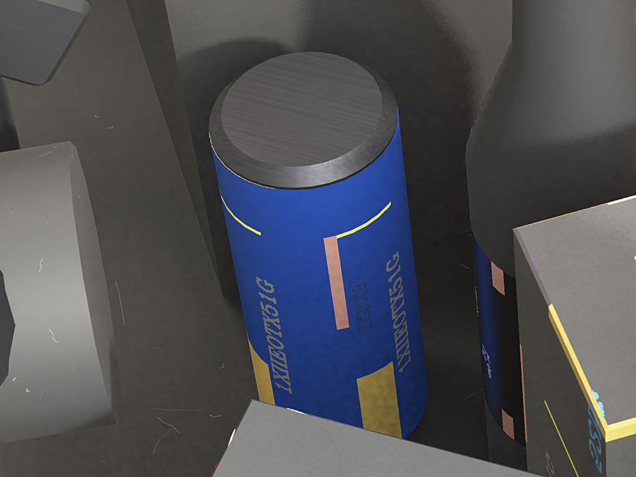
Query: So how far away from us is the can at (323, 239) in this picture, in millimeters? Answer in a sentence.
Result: The distance from the camera to the can at (323, 239) is 678 millimetres.
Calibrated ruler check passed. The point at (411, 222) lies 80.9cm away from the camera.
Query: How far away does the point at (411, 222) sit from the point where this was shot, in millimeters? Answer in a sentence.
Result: The distance between the lens and the point at (411, 222) is 809 millimetres.
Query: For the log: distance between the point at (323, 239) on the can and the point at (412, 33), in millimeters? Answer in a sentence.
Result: As the crow flies, the point at (323, 239) on the can to the point at (412, 33) is 98 millimetres.
